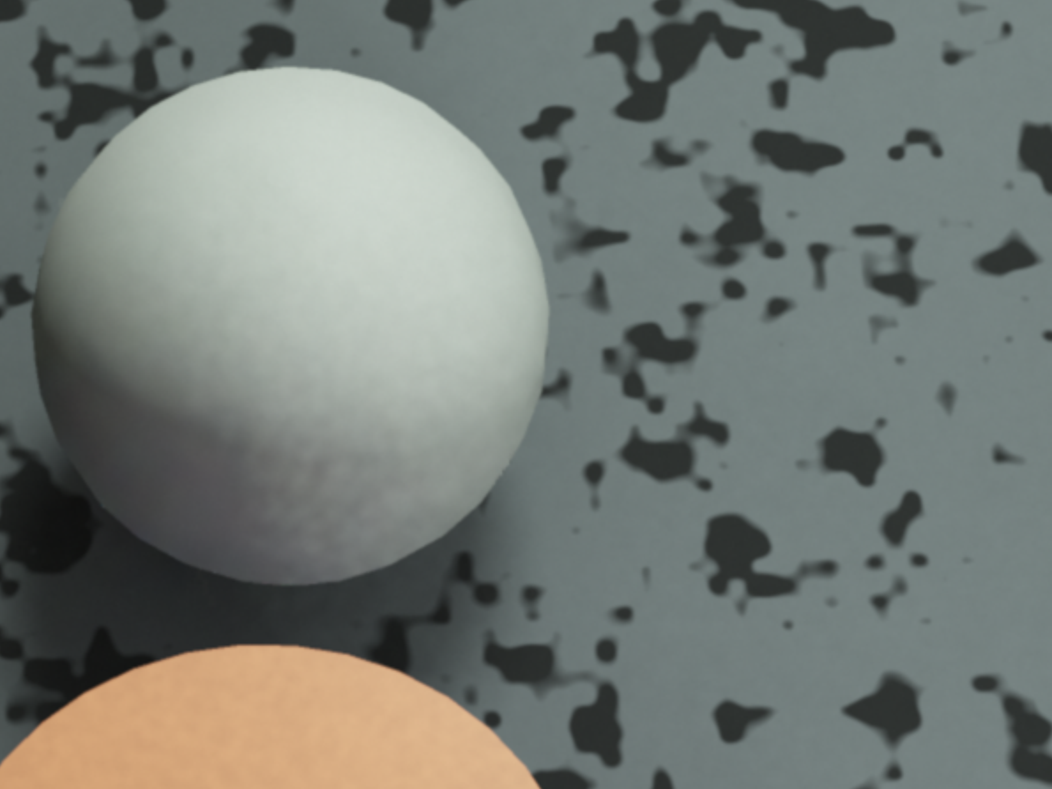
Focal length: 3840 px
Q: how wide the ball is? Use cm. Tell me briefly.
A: Close to 4.1 cm.
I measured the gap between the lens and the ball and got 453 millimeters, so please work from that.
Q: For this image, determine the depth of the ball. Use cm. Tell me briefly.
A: That's 45.3 cm.
